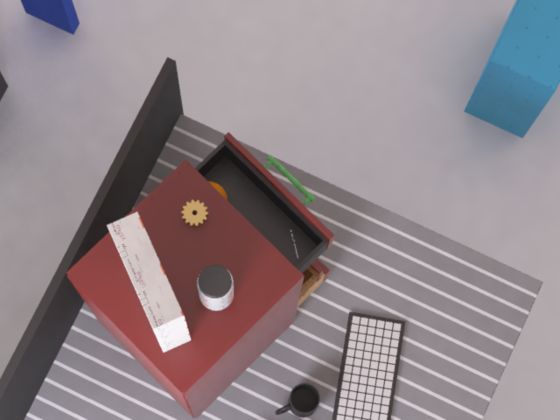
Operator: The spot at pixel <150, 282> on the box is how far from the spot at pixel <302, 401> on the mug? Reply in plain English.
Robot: My estimate is 95 cm.
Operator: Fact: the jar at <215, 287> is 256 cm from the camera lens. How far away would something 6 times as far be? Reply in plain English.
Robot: That comes to 1536 cm.
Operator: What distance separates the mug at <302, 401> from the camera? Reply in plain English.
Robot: Depth: 325 cm.
